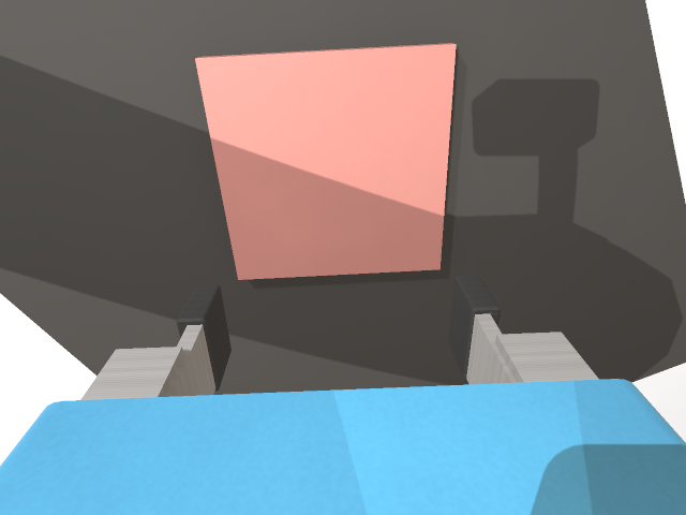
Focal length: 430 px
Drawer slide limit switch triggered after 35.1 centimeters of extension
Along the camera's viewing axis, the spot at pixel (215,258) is 21 centimeters out.
